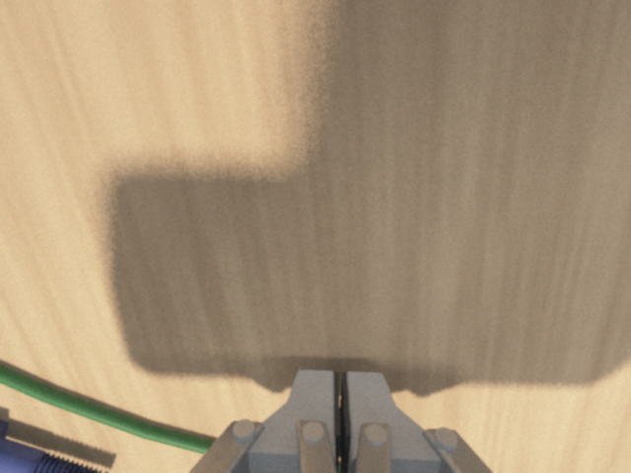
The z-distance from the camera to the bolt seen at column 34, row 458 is 11.2cm.
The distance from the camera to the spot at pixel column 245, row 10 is 7.1cm.
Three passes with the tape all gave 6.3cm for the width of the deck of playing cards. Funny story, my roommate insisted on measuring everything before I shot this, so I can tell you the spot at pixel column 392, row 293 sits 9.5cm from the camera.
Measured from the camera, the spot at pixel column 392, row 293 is 9.5cm away.
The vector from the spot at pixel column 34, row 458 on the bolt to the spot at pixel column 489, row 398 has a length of 14.4cm.
